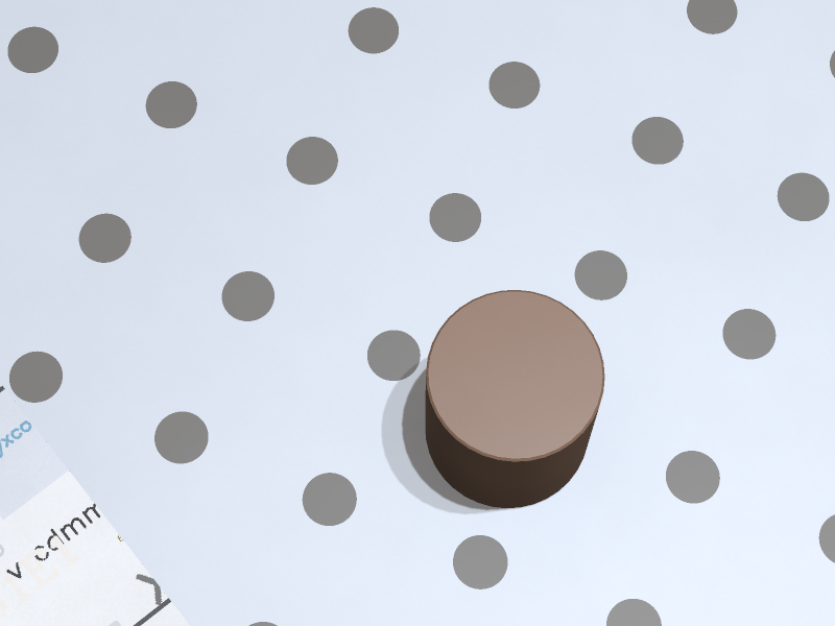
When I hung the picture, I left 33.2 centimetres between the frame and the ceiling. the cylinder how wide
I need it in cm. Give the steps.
Depth: about 57.3 cm
Edges: (426, 396), (600, 401)
Size in the image = sqrt((600 - 426)^2 + (401 - 396)^2) = 174 px
Focal length: about 2160 px
Physical size = depth * size in the image / focal length = 57.3 * 174 / 2160 = 4.6 cm
